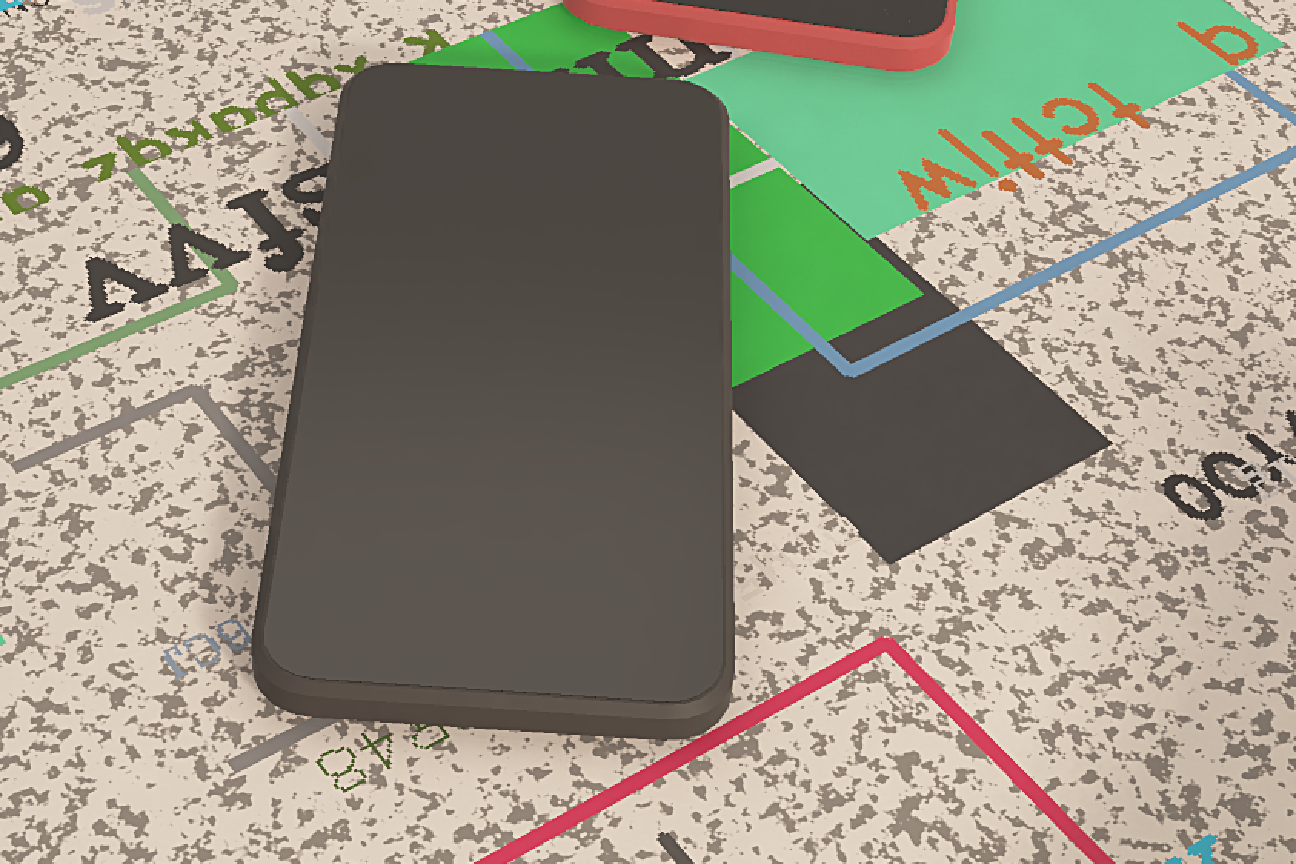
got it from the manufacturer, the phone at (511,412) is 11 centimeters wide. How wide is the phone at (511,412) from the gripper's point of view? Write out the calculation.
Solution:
Actual size = 11.0 cm (as stated)
So the width is 11.0 cm.
